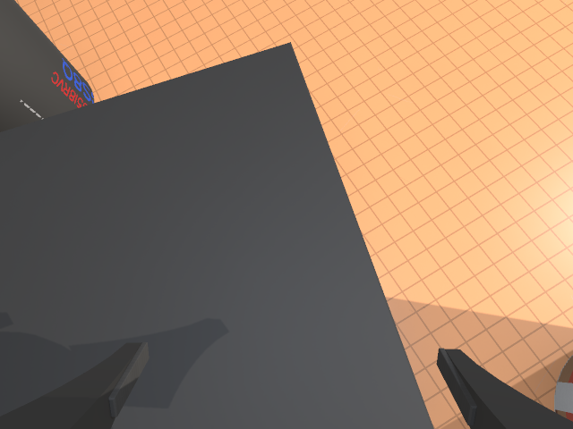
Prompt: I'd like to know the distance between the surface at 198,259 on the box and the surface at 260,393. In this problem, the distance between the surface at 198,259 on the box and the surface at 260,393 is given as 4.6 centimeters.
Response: The answer is 4.6 centimeters.

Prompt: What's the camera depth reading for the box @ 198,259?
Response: The camera is 13.6 centimeters from the box @ 198,259.

